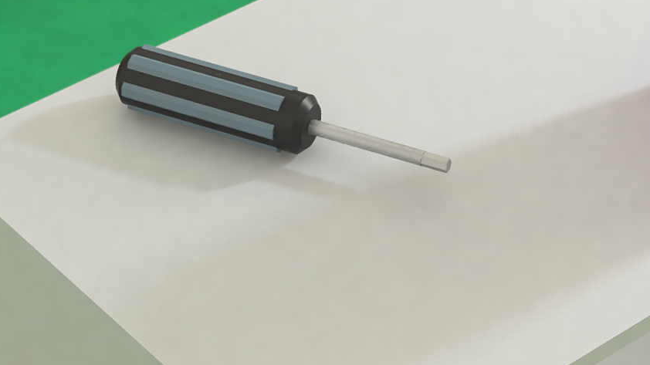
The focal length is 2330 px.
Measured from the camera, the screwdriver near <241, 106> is 861 mm away.
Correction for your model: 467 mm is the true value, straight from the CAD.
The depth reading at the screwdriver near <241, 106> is 467 mm.
